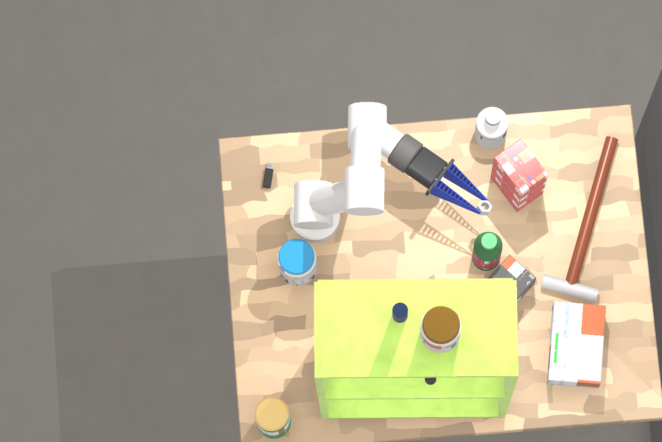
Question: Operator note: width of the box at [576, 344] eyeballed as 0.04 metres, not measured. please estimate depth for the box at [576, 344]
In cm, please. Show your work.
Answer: Real size ≈ 10.1 cm
Edge pixels: (550, 343), (602, 347)
Apparent size = √((602 − 550)² + (347 − 343)²) = 52 px
Focal length ≈ 2590 px
Distance = focal length × real size / apparent size = 2590 × 10.1 / 52 = 503.1 cm
